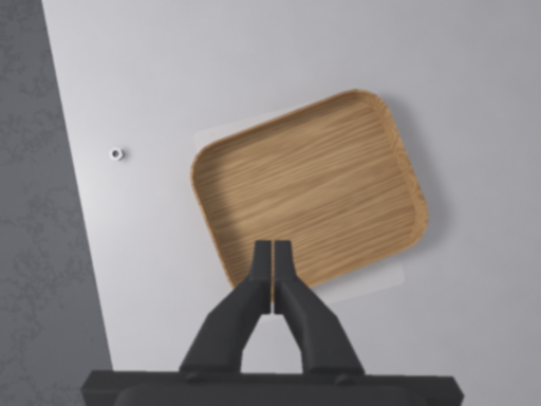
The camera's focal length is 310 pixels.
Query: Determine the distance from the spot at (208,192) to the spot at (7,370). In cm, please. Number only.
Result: 119.9
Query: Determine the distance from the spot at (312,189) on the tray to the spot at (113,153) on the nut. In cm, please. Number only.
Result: 27.8
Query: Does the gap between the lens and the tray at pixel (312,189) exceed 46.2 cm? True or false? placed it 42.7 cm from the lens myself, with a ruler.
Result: false
